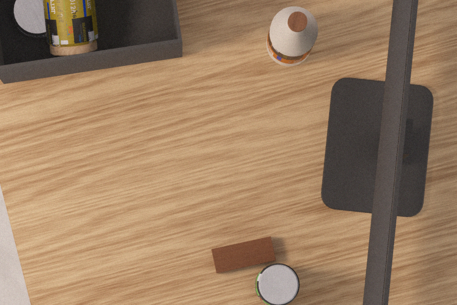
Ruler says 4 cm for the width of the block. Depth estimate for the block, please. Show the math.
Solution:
Actual span ≈ 4.0 cm, as given
Endpoints: (240, 242), (246, 266)
Apparent span = √((246 - 240)² + (266 - 242)²) = 25 px
Focal length ≈ 2340 px
Depth = focal length × actual span / apparent span = 2340 × 4.0 / 25 = 374.4 cm
